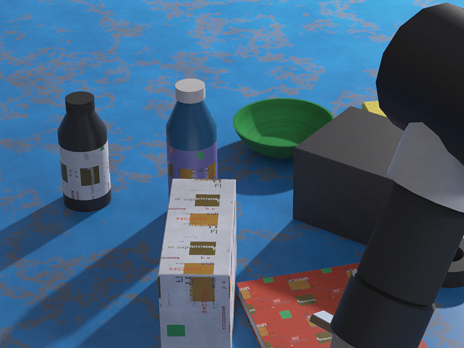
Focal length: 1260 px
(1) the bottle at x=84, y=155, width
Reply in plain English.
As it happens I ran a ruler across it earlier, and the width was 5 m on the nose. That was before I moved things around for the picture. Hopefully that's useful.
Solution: It looks closer to 5 centimeters, so I'd double-check that 5 m.
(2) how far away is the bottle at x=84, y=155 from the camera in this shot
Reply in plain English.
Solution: Roughly 131 centimeters.
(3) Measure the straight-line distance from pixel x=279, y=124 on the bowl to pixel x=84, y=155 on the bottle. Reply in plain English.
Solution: Around 28 centimeters.
